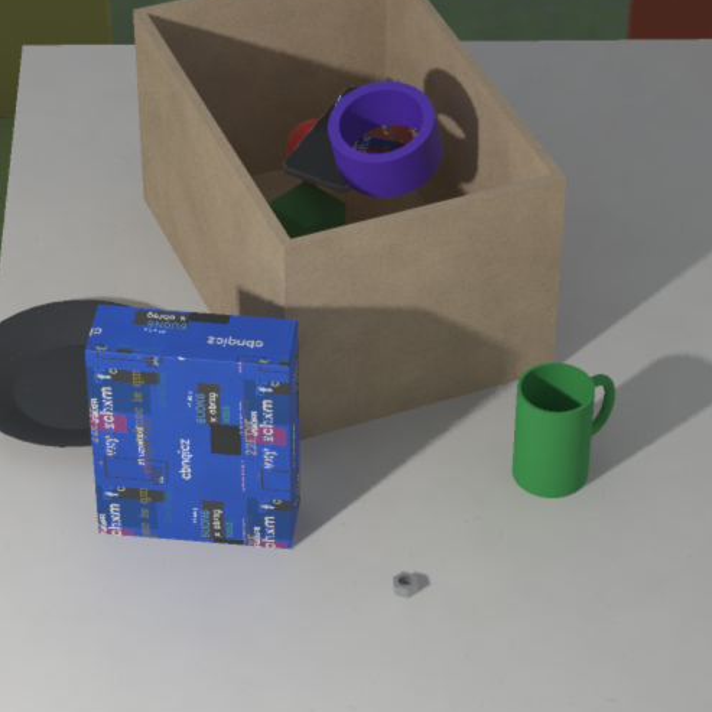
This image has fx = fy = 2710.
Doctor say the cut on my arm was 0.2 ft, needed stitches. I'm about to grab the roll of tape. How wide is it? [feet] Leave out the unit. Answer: 0.3
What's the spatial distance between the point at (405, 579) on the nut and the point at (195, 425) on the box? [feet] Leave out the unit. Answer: 0.7
